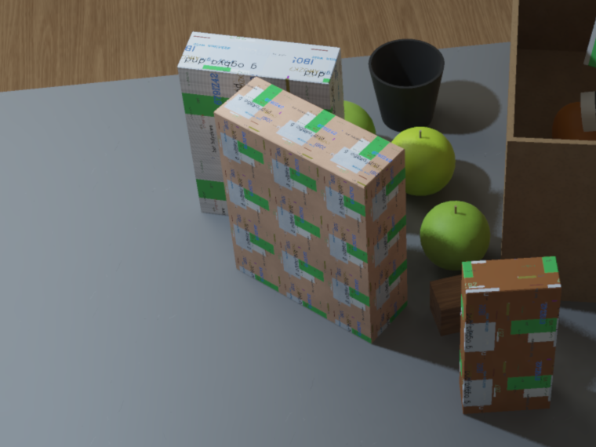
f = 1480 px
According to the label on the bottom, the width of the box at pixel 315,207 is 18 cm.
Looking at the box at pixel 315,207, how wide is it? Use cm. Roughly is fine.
18
